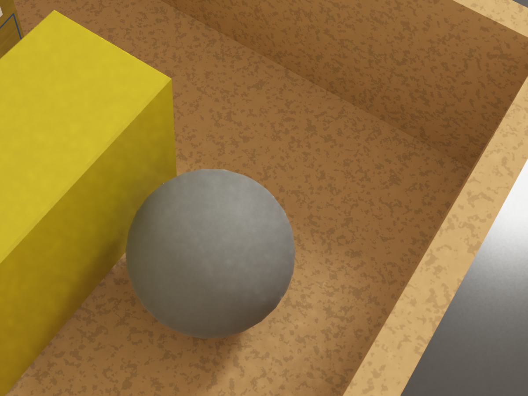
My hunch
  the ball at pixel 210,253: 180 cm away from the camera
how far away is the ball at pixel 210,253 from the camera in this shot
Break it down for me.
True span ≈ 5.1 cm
Opposite edges: (134, 291), (286, 215)
Apparent span = √((286 - 134)² + (291 - 215)²) = 170 px
Focal length ≈ 770 px
Depth = focal length × true span / apparent span = 770 × 5.1 / 170 = 23.1 cm
